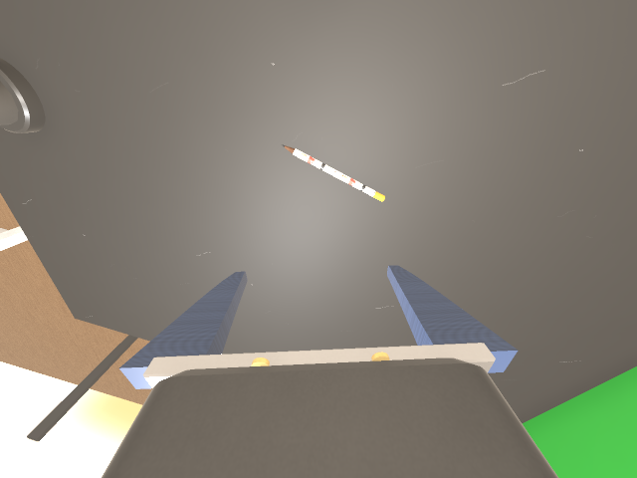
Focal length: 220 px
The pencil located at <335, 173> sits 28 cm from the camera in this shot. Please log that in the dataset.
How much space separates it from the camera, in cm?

28 cm

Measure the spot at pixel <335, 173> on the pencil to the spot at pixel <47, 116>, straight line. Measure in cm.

approx. 42 cm

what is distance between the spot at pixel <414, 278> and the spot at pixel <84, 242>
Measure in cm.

approx. 61 cm

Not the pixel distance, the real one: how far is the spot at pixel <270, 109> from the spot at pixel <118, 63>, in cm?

approx. 19 cm

